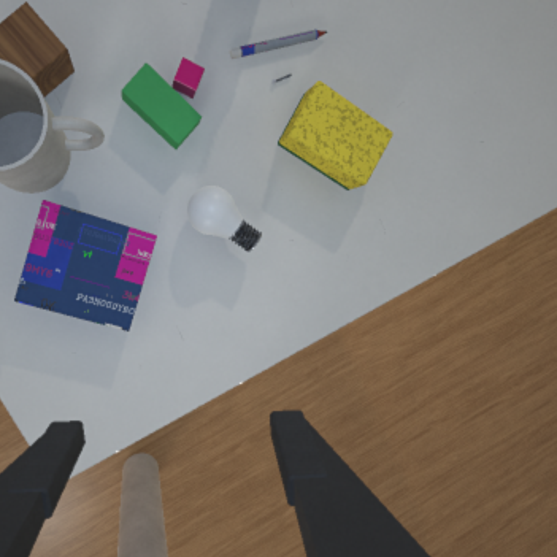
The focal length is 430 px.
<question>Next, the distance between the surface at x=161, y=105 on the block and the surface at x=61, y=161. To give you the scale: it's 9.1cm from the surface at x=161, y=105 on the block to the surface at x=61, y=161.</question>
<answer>Straight line: 9.1cm.</answer>
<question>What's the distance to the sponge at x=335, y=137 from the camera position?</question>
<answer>The depth is 37.8cm.</answer>
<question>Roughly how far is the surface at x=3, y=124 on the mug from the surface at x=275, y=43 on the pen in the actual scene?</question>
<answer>I get 23.5cm.</answer>
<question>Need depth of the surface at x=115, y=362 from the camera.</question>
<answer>That's 35.6cm.</answer>
